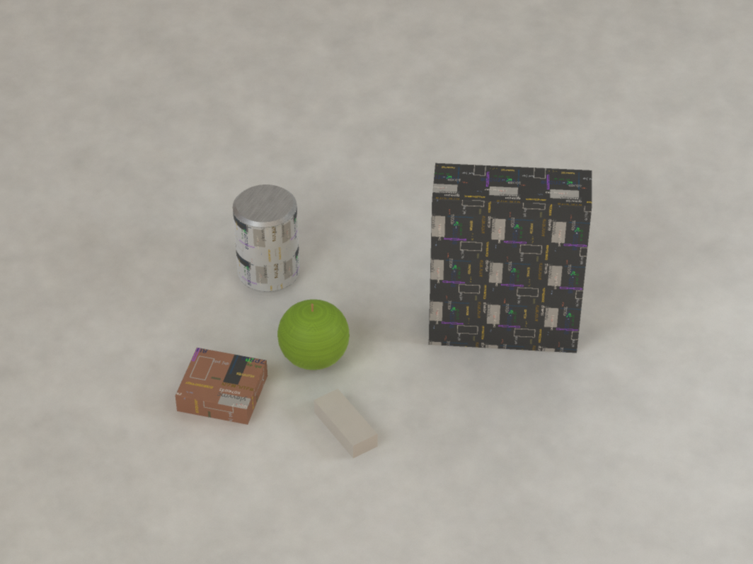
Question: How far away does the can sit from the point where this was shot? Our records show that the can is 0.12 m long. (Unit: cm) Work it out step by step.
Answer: Actual size = 12.0 cm (given)
Edge pixels: (263, 184), (269, 291)
Apparent size = sqrt((269 - 263)^2 + (291 - 184)^2) = 107 px
Focal length: about 1850 px
Distance = focal length * actual size / apparent size = 1850 * 12.0 / 107 = 207.5 cm
